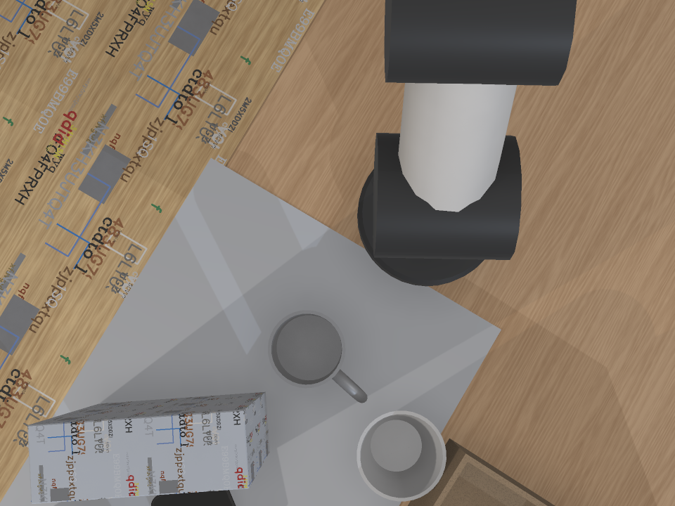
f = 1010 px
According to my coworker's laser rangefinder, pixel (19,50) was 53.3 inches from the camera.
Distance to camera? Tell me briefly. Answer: It's 53.3 inches away.
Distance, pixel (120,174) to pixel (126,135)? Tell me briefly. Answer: It comes to 2.1 inches.
